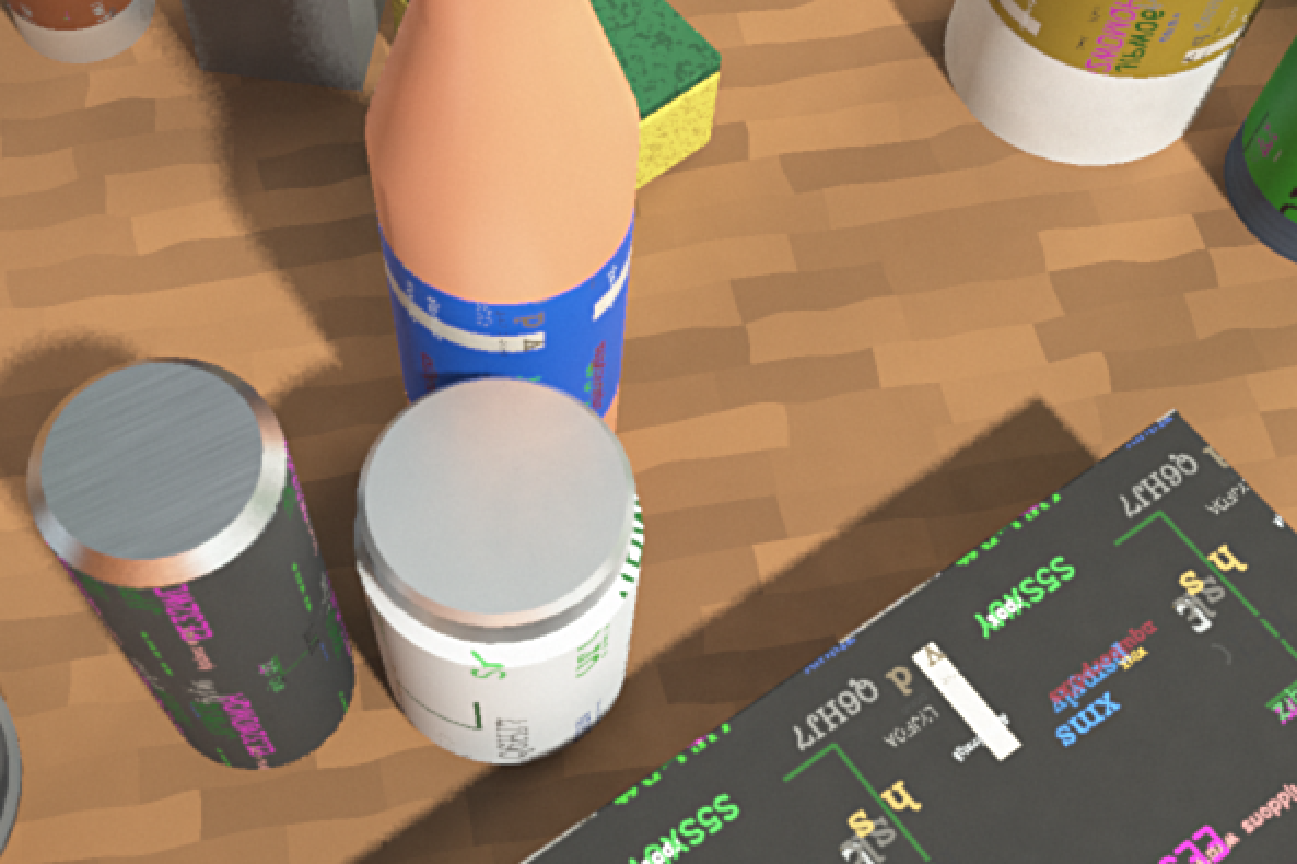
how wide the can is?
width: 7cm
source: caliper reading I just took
7cm

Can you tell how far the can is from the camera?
43cm

